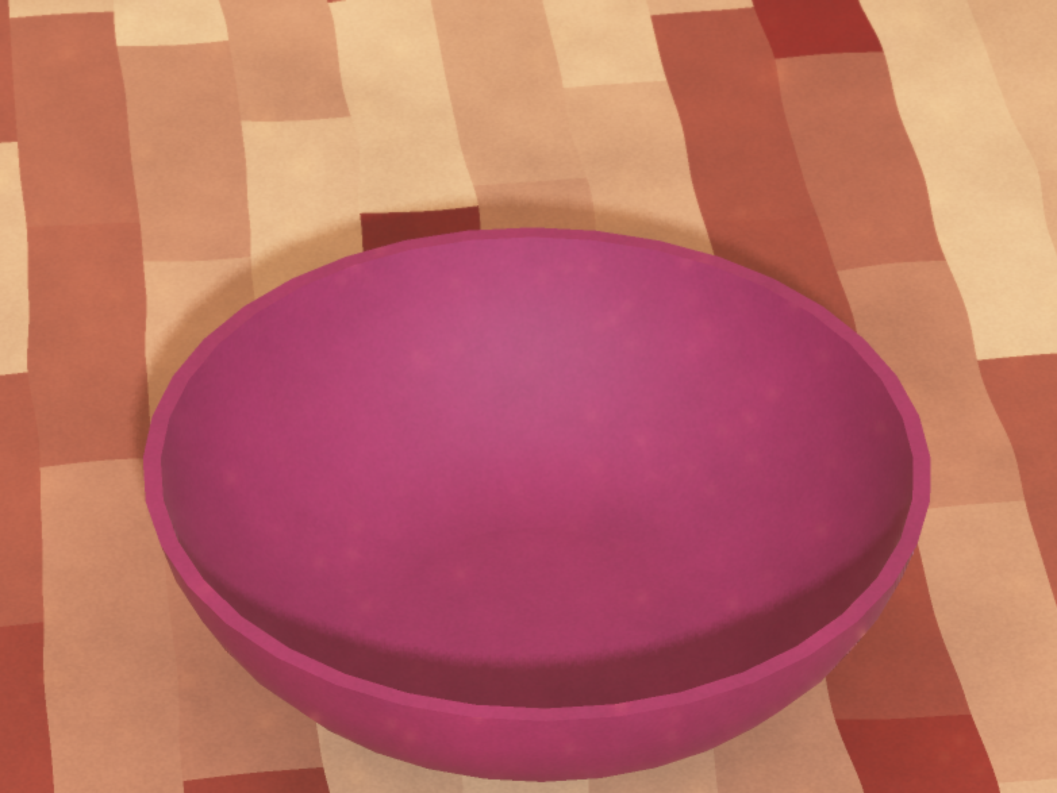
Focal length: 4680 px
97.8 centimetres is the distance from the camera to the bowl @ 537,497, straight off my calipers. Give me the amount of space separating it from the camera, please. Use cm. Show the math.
Depth ≈ 97.8 cm (as stated)
Answer: 97.8 cm
